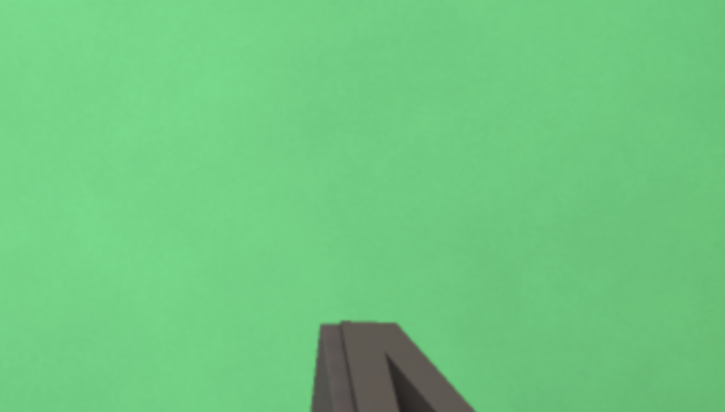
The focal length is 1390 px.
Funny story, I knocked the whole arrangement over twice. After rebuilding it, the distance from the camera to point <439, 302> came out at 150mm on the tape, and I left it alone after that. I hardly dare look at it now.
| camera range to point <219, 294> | 149mm |
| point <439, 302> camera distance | 150mm |
